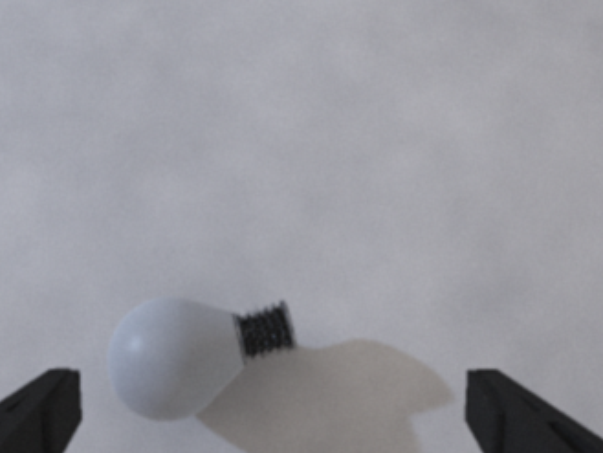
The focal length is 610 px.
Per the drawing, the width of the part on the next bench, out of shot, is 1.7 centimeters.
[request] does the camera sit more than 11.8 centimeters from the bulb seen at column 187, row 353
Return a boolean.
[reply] True
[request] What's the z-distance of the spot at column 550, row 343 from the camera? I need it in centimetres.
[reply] I'd say 18.2 centimeters.
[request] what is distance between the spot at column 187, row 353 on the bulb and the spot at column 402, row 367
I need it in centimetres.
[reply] About 6.4 centimeters.
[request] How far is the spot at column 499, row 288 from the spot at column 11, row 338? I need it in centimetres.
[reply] 13.8 centimeters or so.
